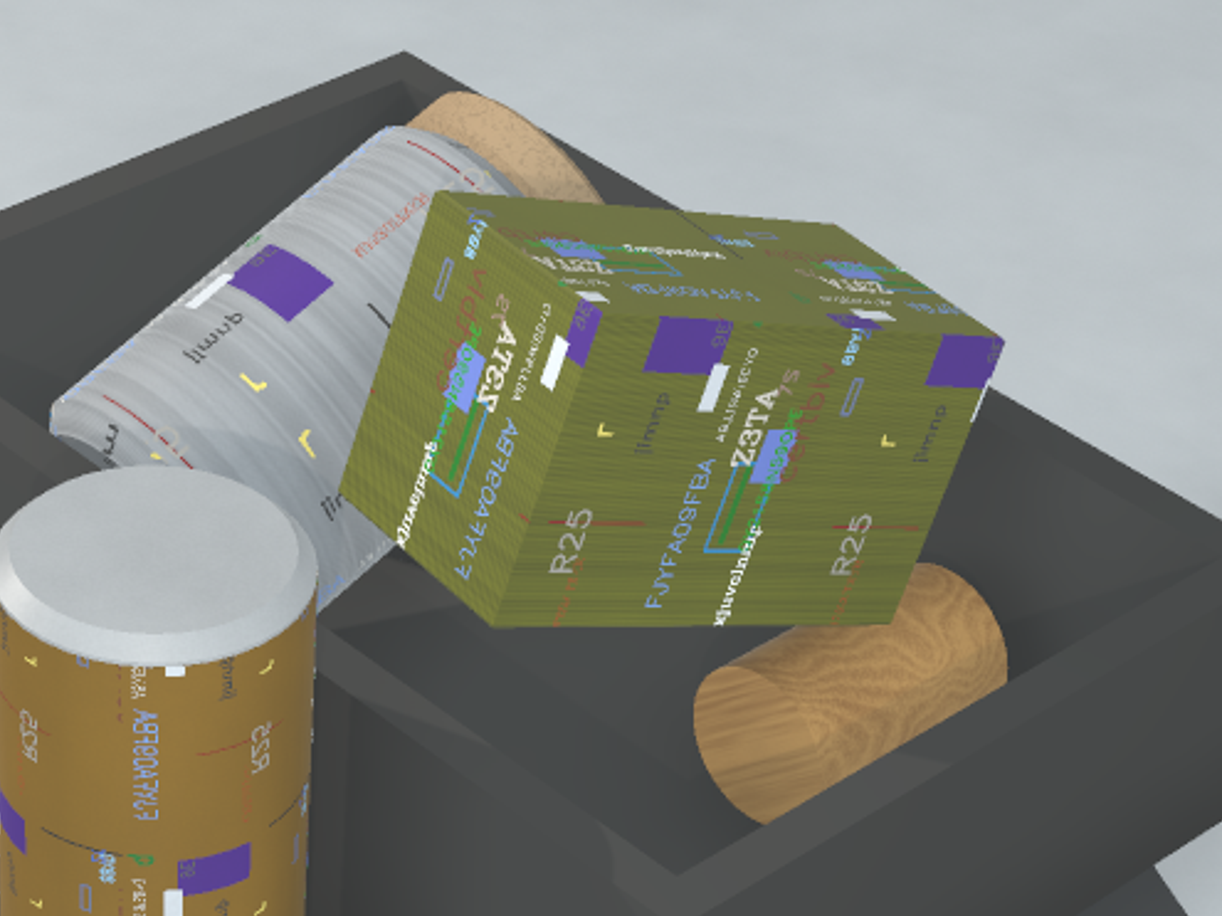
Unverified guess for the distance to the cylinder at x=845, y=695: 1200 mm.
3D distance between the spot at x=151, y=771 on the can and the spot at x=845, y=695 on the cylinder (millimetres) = 192
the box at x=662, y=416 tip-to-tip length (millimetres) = 137
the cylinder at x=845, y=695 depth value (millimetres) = 858
